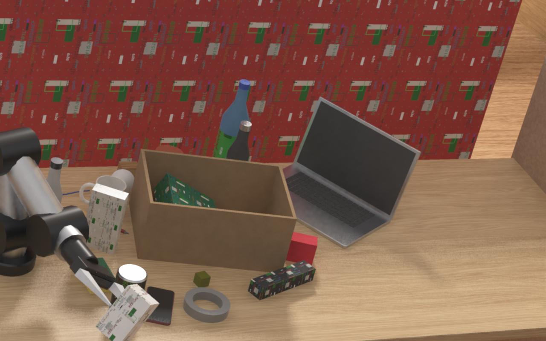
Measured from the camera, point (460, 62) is 5.6 m away.
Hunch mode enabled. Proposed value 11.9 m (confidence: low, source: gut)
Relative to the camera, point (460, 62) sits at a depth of 5.6 m.
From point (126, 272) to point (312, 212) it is 0.8 m.
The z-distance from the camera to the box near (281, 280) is 4.6 m.
